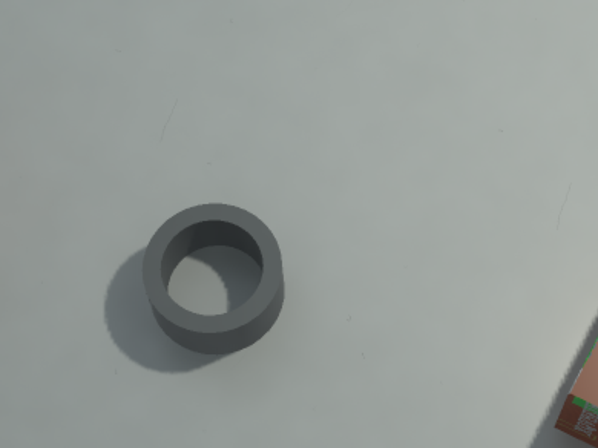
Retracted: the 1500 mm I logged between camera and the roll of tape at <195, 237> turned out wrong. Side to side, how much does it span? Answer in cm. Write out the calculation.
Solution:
Depth ≈ 113.7 cm
Edges: (143, 279), (282, 279)
Size in pixels = 282 - 143 = 139 px
Focal length ≈ 1550 px
Real size = depth · size in pixels / focal length = 113.7 · 139 / 1550 = 10.2 cm
